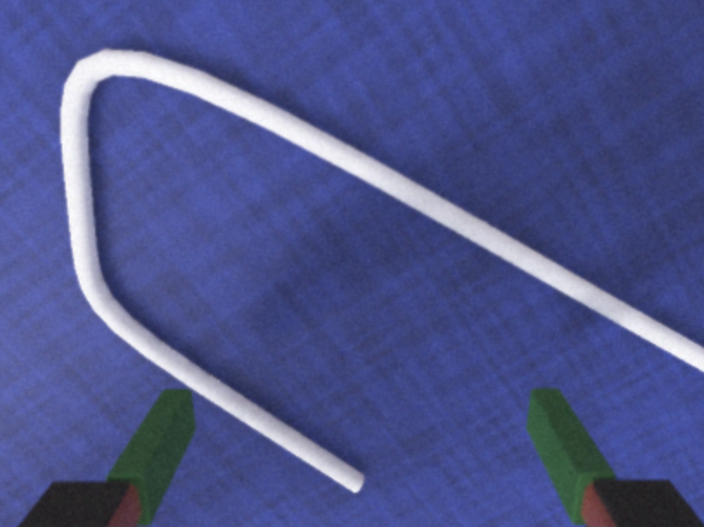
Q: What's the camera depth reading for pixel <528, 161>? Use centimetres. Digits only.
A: 13.8
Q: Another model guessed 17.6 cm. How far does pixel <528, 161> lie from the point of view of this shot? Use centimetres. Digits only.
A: 13.8
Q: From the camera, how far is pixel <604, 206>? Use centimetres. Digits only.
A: 14.2
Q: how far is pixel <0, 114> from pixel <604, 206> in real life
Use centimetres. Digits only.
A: 17.9
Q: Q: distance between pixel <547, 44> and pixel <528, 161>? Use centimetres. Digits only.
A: 3.2
